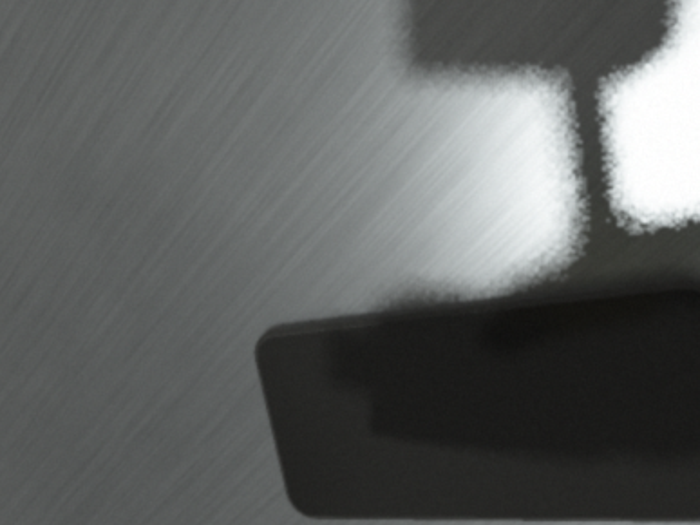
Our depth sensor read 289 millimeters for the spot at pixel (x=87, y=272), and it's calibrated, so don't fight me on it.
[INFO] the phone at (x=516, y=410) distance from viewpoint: 232 millimeters
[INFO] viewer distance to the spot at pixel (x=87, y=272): 289 millimeters
